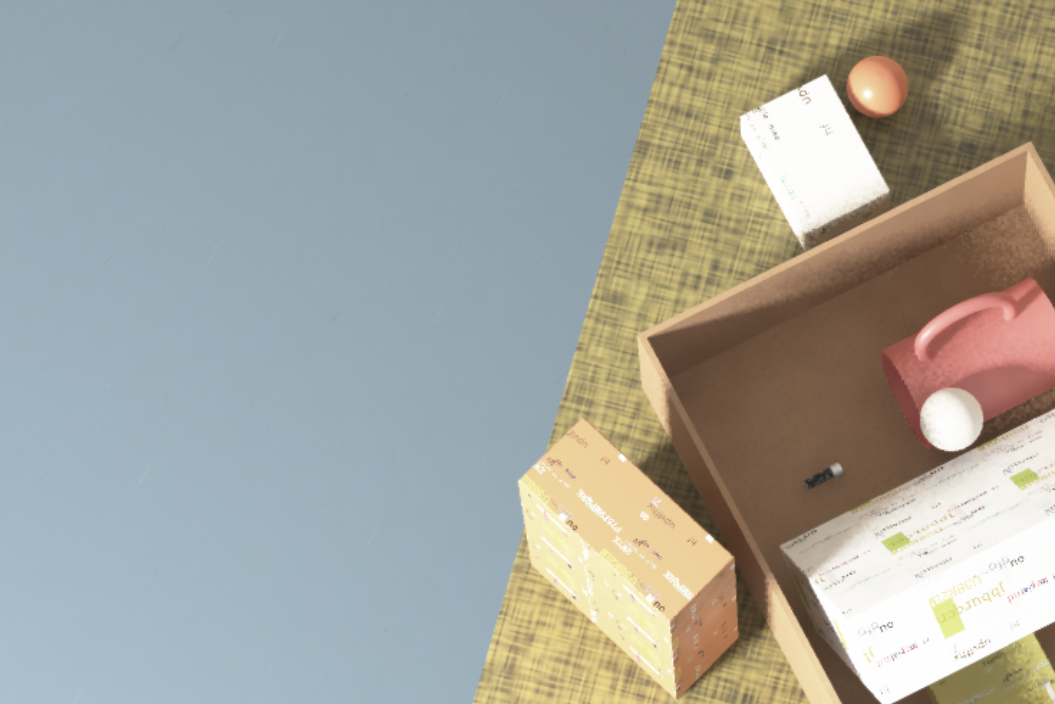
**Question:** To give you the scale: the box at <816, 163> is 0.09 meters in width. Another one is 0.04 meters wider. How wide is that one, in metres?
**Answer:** Going by the figure you gave, it's 0.13 meters.

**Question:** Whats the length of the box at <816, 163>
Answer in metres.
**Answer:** It's 0.13 meters long.

